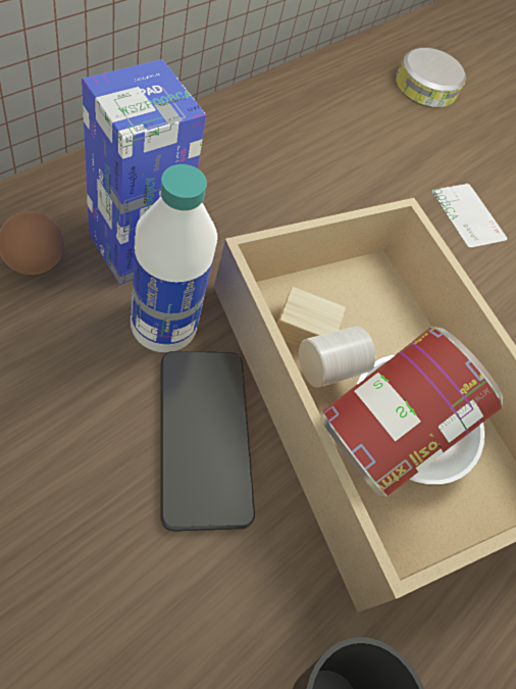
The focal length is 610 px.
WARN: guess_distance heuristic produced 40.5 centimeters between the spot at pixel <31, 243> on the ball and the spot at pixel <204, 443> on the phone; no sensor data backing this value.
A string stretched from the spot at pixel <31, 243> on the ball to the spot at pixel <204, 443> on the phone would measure 22.4 centimeters.
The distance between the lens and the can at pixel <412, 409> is 42.1 centimeters.
